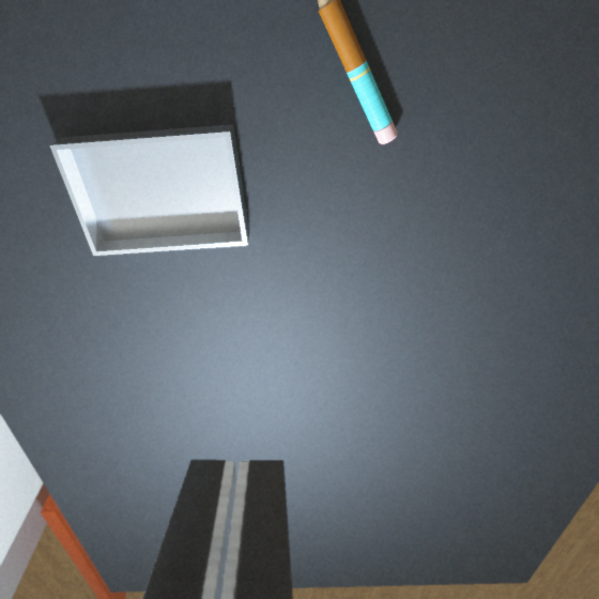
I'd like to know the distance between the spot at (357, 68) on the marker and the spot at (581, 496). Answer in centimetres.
65.3 cm.
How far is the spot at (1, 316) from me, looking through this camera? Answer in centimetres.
39.9 cm.
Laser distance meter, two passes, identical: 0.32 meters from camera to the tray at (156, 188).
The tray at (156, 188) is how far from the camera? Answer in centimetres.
32 cm.
